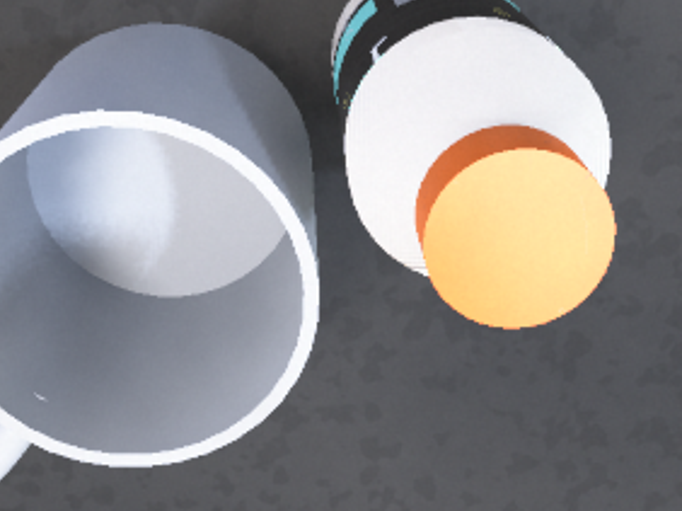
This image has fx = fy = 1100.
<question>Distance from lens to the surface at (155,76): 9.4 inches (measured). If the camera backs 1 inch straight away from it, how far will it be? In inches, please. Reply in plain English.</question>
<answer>It works out to 10.4 inches.</answer>
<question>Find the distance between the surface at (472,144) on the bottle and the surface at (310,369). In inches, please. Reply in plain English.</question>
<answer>The vector from the surface at (472,144) on the bottle to the surface at (310,369) has a length of 6.6 inches.</answer>
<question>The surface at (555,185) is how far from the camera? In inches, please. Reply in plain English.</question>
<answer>The surface at (555,185) sits 6.8 inches from the camera.</answer>
